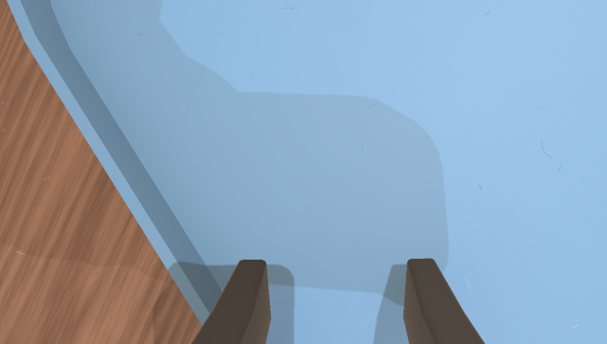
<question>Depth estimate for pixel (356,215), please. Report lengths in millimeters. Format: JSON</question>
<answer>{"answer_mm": 113}</answer>
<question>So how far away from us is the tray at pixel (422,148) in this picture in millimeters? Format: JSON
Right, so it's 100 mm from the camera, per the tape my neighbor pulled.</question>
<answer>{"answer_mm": 100}</answer>
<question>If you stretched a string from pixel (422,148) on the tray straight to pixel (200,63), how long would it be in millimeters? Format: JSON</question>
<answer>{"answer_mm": 65}</answer>
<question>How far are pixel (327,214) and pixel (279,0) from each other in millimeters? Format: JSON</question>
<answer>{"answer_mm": 59}</answer>
